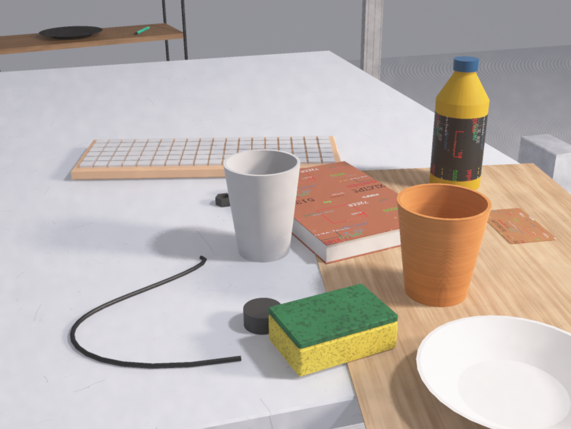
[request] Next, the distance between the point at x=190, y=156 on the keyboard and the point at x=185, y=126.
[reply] About 20.2 centimeters.
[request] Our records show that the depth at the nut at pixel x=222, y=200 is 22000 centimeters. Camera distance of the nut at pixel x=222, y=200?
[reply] 22000 centimeters can't be right. It looks like about 84.8 centimeters.
